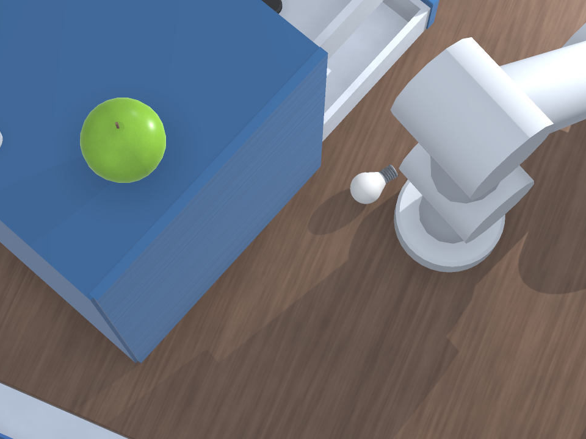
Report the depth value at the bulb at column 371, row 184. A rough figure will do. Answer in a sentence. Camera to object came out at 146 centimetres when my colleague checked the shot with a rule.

Along the camera's viewing axis, the bulb at column 371, row 184 is 146 centimetres out.

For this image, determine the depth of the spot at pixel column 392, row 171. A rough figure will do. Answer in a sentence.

The z-distance from the camera to the spot at pixel column 392, row 171 is 147 centimetres.

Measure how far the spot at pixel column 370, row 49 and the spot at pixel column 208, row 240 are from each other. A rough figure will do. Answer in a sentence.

Going straight from the spot at pixel column 370, row 49 to the spot at pixel column 208, row 240 covers 36 centimetres.

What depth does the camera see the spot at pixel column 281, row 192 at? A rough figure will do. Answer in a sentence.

The spot at pixel column 281, row 192 has a depth from the camera of 143 centimetres.

